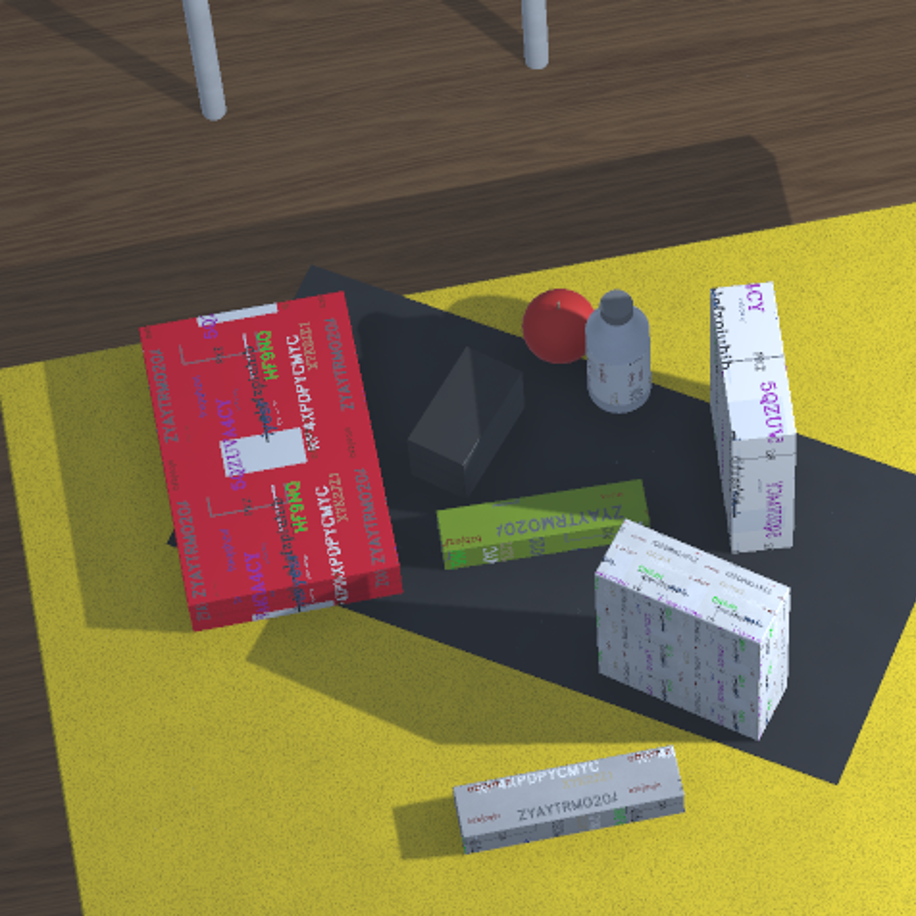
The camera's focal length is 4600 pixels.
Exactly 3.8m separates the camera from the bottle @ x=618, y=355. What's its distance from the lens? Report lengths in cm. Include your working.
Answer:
Depth = 380.0 cm (from the question)
So the depth is 380.0 cm.
